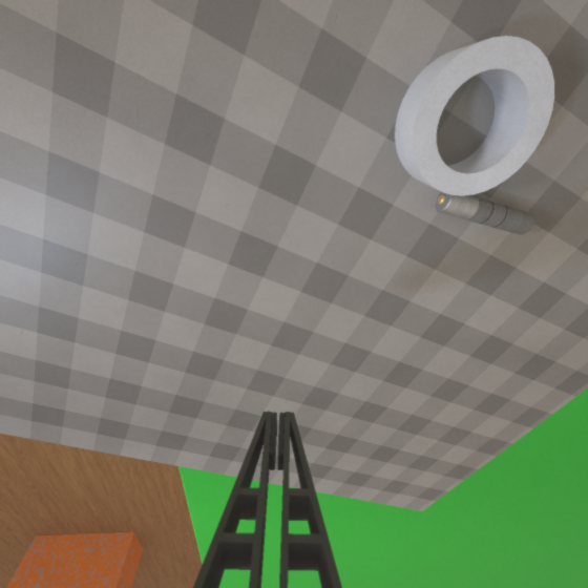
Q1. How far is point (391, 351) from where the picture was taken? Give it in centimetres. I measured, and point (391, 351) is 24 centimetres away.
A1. 24 cm

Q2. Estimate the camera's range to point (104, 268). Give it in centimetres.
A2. 18.9 cm

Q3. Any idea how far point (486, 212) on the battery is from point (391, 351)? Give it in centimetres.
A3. 11.9 cm

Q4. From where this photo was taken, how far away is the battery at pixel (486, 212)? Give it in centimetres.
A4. 17 cm

